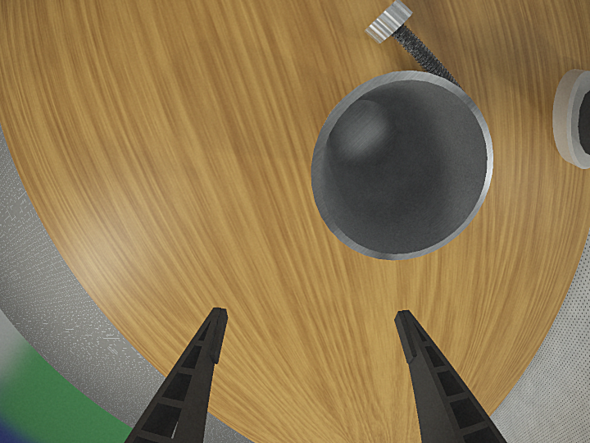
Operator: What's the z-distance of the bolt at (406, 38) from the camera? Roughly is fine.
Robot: about 4 inches
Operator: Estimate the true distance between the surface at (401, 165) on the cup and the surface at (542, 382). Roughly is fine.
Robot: about 38 inches
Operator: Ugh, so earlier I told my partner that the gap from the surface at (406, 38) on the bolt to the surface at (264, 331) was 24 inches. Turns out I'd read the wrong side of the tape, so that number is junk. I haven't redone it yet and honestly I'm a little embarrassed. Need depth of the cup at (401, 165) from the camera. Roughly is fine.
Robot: about 6 inches
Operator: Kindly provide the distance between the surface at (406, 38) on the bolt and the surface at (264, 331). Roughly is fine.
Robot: about 10 inches
